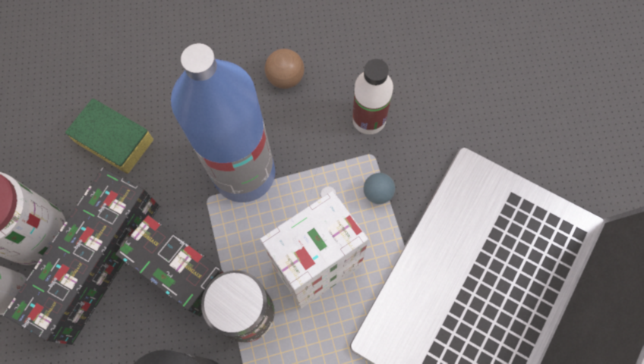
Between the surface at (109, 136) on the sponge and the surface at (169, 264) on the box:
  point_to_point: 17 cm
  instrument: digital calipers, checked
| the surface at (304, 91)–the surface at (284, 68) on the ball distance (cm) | 4.7 |
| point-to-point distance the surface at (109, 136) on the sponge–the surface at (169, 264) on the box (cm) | 17 |
